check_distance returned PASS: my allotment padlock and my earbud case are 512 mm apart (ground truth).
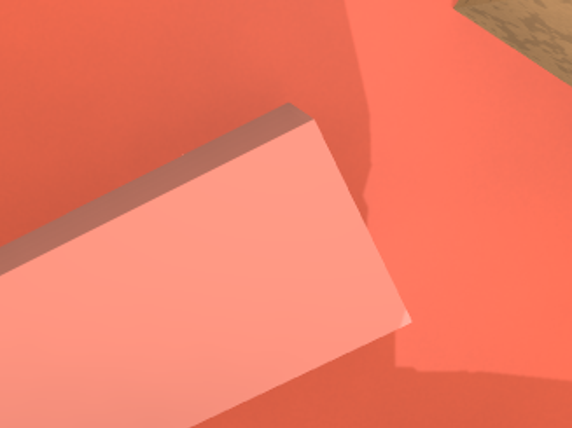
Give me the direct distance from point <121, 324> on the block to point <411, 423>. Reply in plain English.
67 mm or so.
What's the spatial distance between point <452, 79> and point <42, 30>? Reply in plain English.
That's roughly 71 mm.
